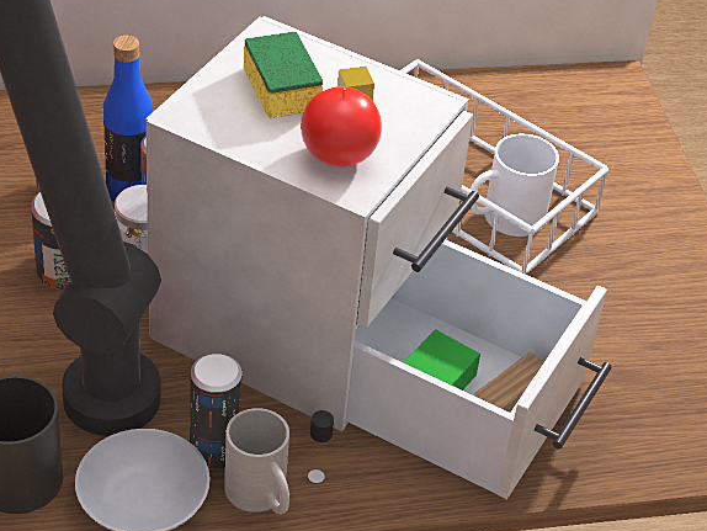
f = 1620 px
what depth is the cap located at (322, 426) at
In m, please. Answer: 1.77 meters.
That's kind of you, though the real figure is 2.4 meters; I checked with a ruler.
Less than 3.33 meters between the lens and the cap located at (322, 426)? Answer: Yes.
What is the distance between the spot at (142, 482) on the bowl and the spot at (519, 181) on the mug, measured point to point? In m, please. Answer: 0.82 meters.
